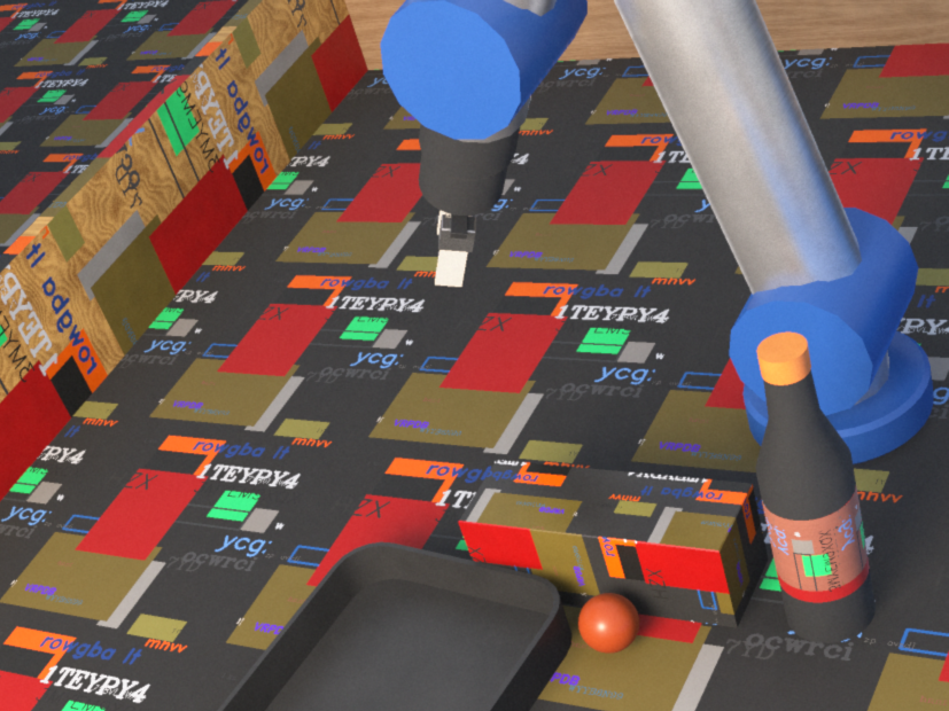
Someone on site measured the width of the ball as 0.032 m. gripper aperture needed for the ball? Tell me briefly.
Edge to edge, the ball spans 0.032 m.
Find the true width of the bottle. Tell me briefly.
For the bottle, the width is 0.045 m.
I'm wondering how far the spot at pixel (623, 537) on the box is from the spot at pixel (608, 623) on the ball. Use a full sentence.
The Euclidean distance from the spot at pixel (608, 623) on the ball to the spot at pixel (623, 537) on the box measures 0.047 m.
